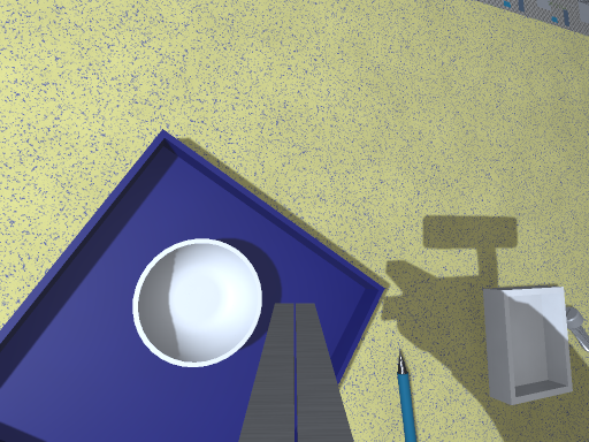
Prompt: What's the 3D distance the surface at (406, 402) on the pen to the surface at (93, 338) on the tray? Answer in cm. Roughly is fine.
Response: It comes to 25 centimetres.

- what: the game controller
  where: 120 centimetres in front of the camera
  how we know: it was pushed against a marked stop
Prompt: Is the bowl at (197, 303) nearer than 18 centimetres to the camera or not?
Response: nope

